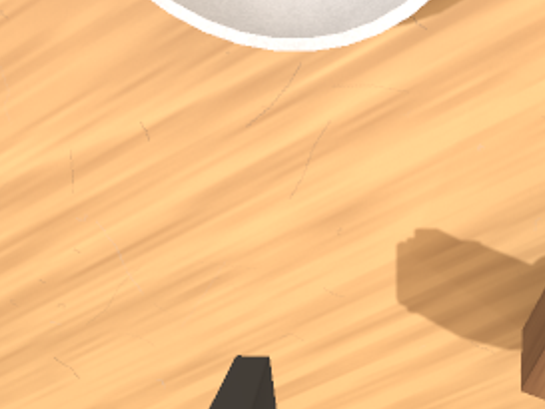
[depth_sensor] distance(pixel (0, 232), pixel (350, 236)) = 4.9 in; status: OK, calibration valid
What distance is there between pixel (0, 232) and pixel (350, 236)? It comes to 4.9 in.
